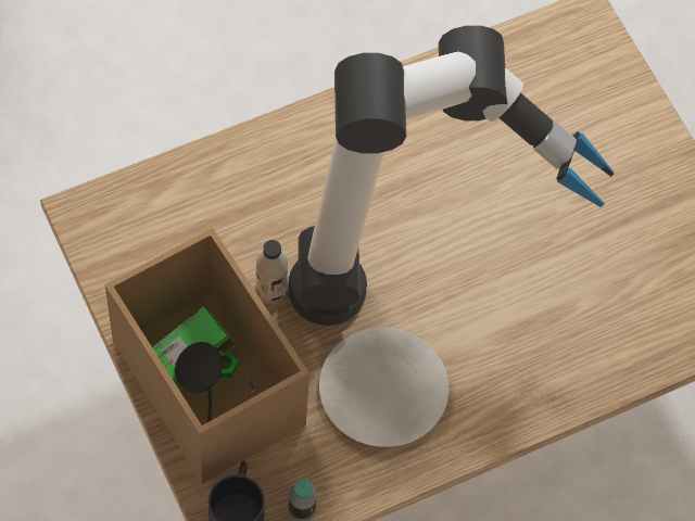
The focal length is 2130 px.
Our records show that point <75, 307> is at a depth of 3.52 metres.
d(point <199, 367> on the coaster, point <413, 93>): 0.53 metres
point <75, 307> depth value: 3.52 metres
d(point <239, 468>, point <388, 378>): 0.26 metres
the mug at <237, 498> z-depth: 2.81 metres
